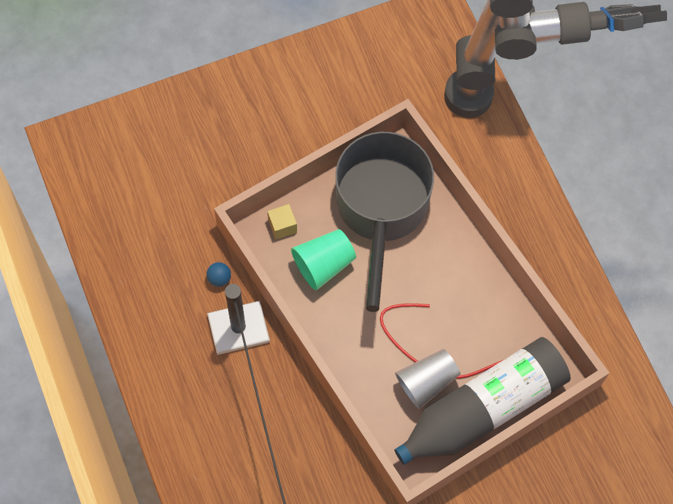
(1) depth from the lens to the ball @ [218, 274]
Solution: ~242 cm
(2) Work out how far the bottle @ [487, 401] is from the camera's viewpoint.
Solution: ~229 cm
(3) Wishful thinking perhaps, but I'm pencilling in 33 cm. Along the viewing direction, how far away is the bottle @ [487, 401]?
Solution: ~229 cm
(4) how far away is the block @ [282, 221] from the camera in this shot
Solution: ~245 cm
